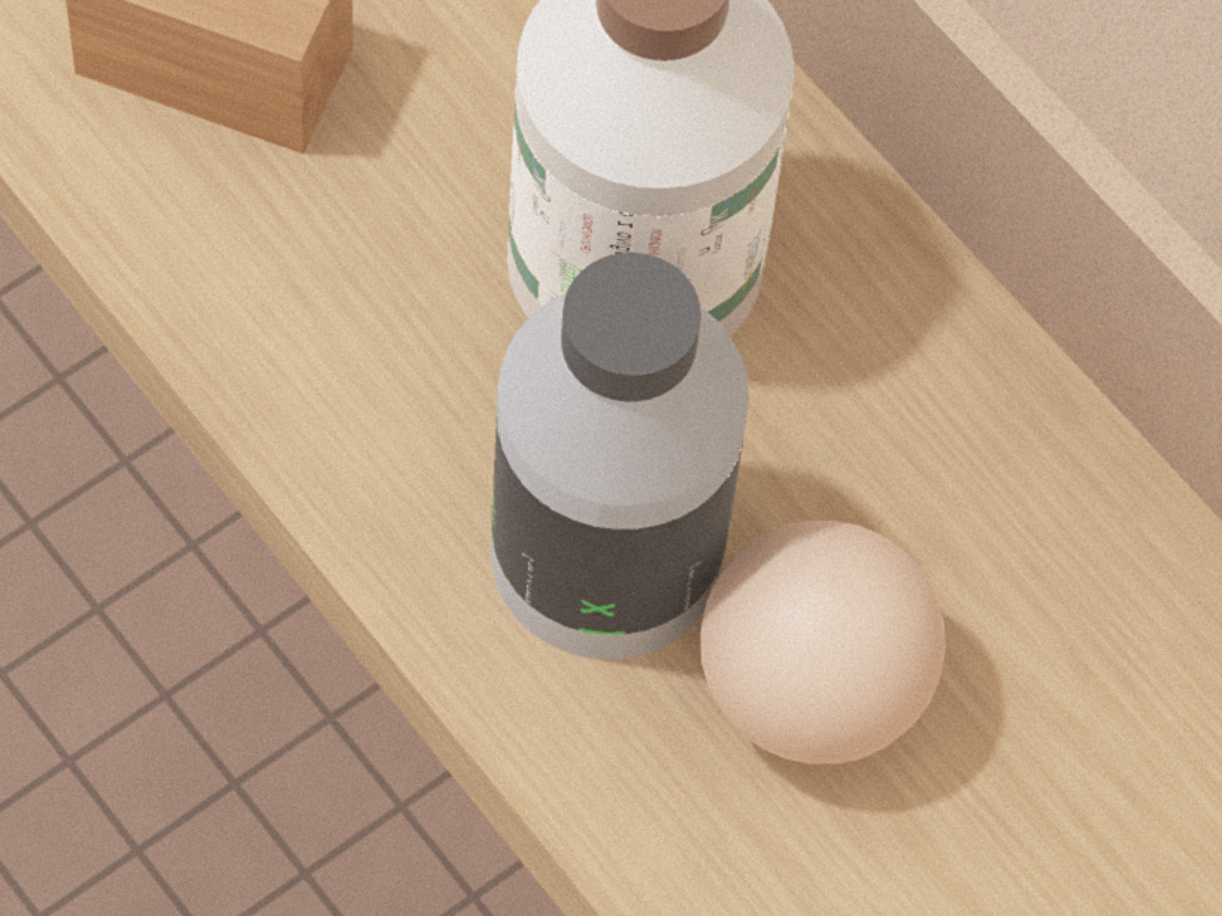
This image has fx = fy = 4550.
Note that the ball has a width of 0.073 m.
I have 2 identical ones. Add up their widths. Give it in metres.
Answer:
0.146 m
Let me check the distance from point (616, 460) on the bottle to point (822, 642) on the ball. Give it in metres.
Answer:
0.09 m
